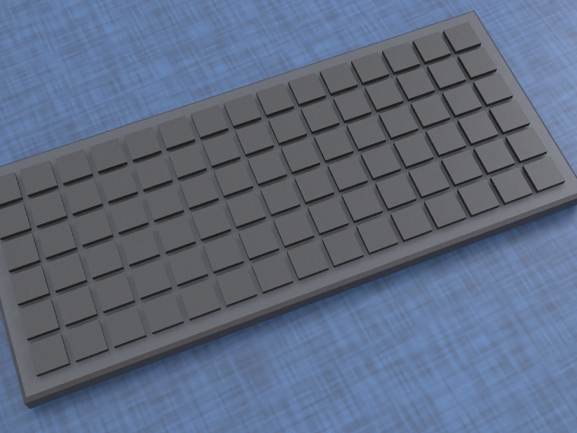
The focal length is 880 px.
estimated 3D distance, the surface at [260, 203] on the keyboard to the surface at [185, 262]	5.1cm
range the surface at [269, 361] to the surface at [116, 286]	8.4cm
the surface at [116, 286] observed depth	43.1cm
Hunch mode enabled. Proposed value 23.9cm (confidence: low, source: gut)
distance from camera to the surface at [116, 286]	43.1cm
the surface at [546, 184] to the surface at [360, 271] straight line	10.9cm
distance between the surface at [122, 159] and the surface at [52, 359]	11.1cm
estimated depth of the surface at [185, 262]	43.7cm
